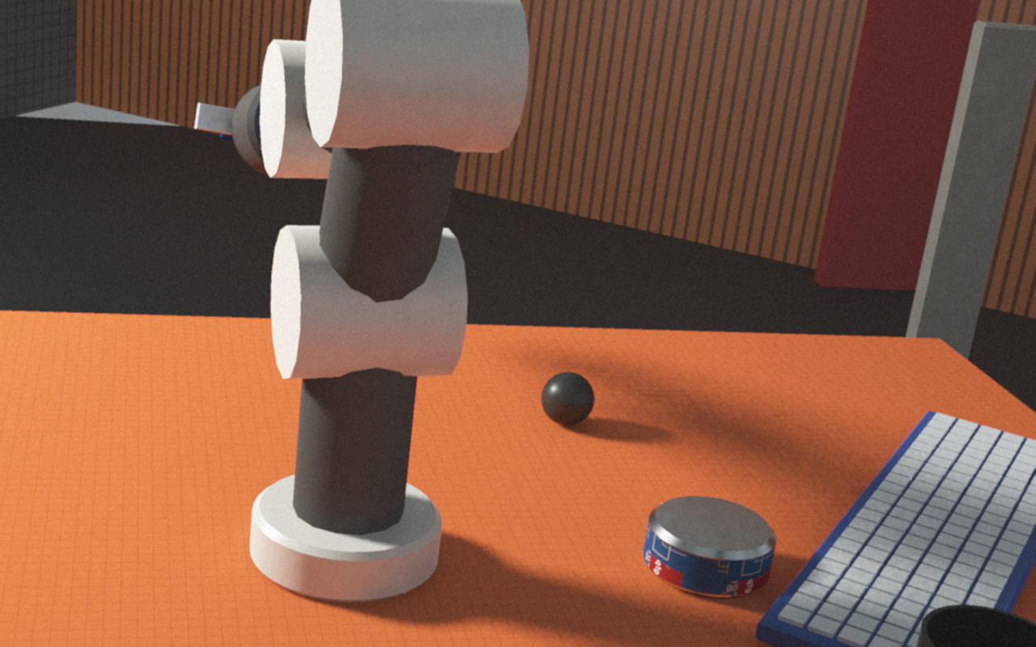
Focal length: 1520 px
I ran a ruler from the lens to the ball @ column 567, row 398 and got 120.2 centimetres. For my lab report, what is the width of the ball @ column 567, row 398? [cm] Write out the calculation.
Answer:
Depth ≈ 120.2 cm (as stated)
Edge pixels: (541, 398), (594, 398)
Span in the image = 594 - 541 = 53 px
Physical span = depth · span in the image / focal length = 120.2 · 53 / 1520 = 4.2 cm
